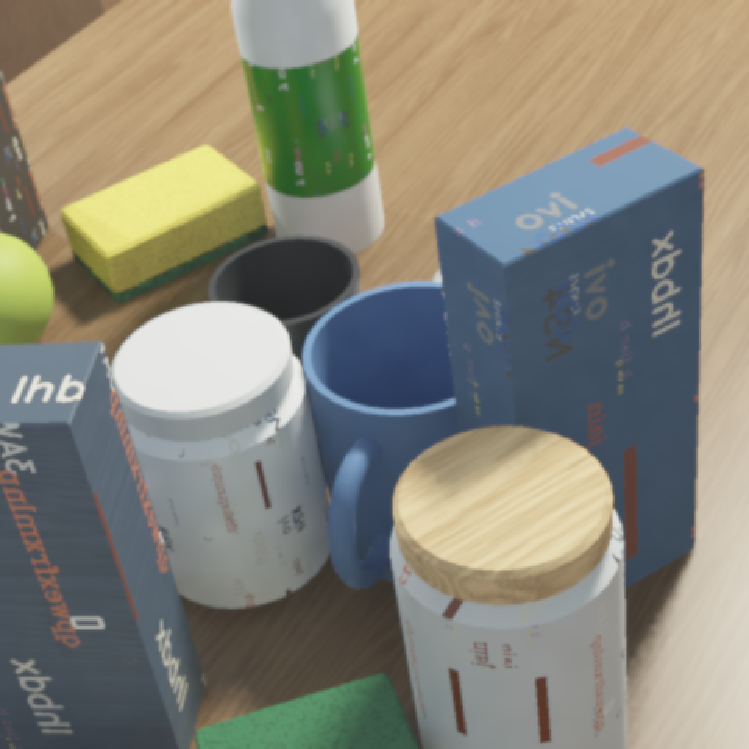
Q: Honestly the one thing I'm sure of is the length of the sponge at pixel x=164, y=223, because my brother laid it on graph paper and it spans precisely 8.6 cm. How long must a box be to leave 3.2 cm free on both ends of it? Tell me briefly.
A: That would be 15 cm.
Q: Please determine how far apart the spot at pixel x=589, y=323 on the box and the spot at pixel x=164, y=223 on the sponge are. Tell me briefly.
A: Straight line: 27.1 cm.
